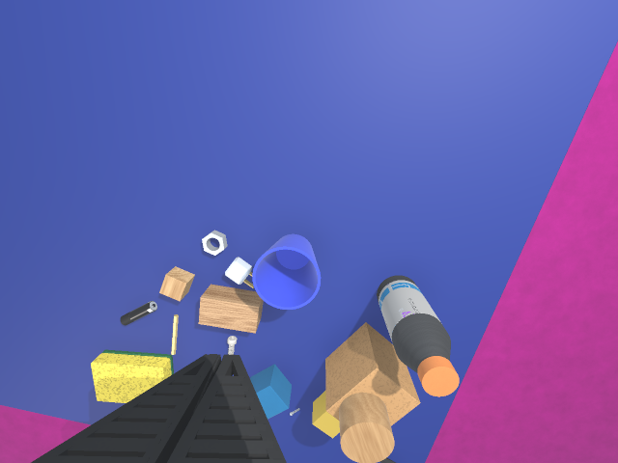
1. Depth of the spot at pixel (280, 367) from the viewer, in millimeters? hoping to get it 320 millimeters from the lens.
443 millimeters.
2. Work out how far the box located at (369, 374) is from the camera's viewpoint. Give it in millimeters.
334 millimeters.
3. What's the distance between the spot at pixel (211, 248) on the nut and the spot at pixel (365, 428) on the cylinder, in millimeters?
261 millimeters.
